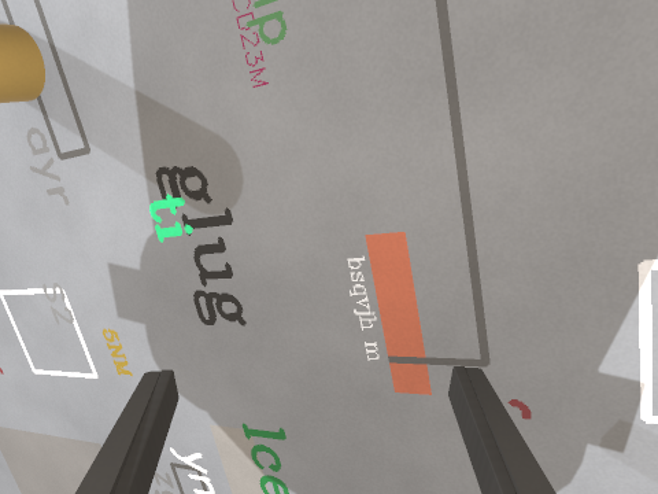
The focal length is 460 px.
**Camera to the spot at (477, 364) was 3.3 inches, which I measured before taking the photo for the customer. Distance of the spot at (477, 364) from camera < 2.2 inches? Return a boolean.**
False

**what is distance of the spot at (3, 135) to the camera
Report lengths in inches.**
4.3

